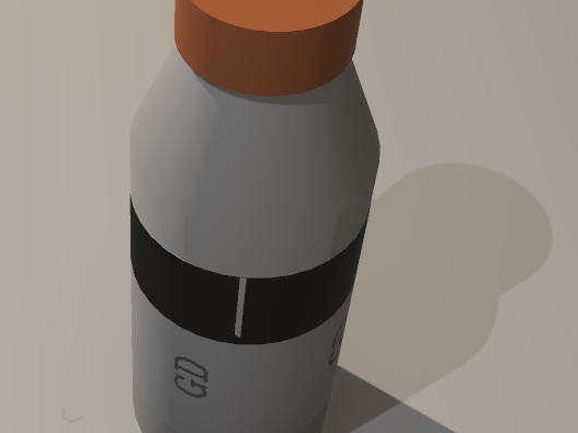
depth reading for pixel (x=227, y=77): 18.3cm
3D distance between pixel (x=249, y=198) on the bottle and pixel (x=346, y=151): 1.8cm
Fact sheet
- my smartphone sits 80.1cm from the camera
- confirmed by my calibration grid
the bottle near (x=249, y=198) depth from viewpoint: 19.5cm
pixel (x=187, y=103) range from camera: 19.2cm
